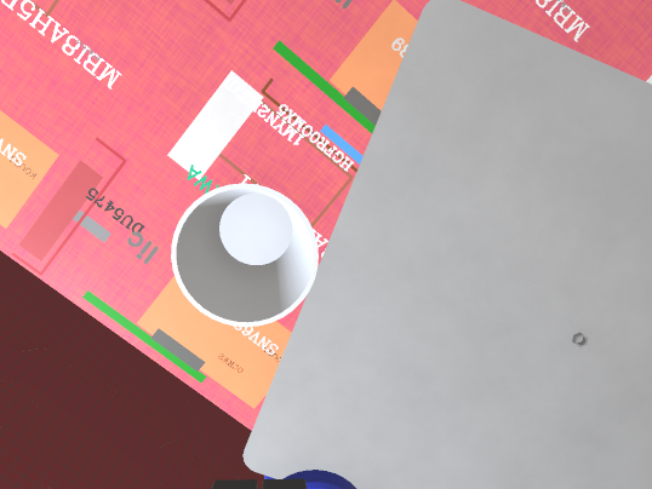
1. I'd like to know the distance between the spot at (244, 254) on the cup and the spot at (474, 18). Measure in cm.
roughly 23.5 centimeters
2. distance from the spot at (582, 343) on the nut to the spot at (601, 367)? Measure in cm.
Estimated: 3 centimeters.
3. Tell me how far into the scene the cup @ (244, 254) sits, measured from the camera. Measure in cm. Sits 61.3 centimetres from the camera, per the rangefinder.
The stated value is 61.3 centimeters.
